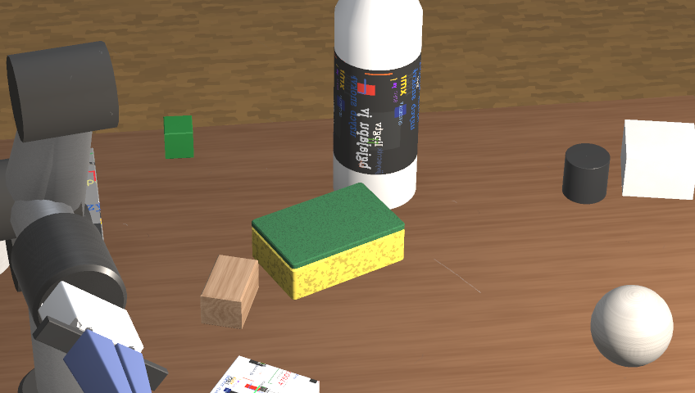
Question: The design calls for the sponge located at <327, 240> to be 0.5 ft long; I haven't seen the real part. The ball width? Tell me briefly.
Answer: That'd be about 0.2 ft.

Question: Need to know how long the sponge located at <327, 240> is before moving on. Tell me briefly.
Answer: 0.4 ft, roughly.

